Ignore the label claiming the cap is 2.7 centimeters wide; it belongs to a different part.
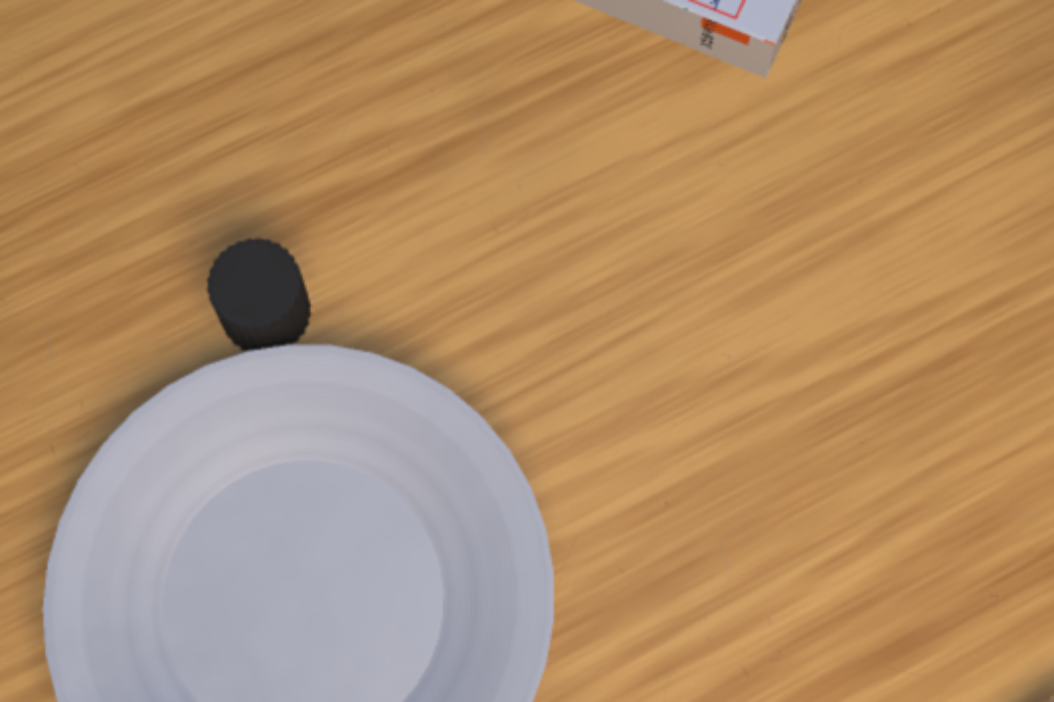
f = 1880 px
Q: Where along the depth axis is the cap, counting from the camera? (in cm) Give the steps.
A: Real size ~ 3.0 cm
Endpoints: (215, 309), (301, 280)
Apparent size = sqrt((301 - 215)**2 + (309 - 280)**2) = 91 px
Depth = focal length * real size / apparent size = 1880 * 3.0 / 91 = 62.0 cm
